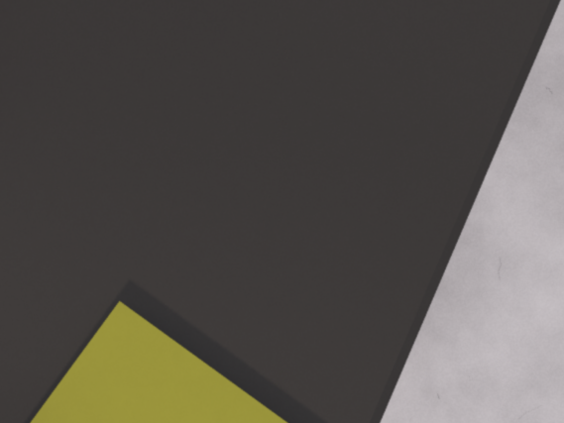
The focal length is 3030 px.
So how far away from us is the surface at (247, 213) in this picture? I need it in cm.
58.3 centimetres

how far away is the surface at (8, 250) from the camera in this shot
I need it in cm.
58.1 centimetres

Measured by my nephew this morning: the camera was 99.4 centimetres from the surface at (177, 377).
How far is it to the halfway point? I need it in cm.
49.7 centimetres

